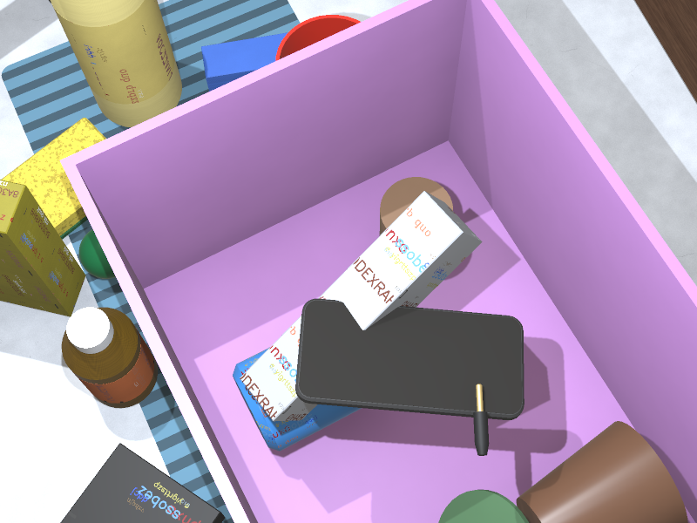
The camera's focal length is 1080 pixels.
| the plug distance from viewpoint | 66.9 centimetres |
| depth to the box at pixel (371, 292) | 69.8 centimetres |
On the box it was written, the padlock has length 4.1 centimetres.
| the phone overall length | 14.5 centimetres |
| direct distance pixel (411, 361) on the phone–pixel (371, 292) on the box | 5.1 centimetres |
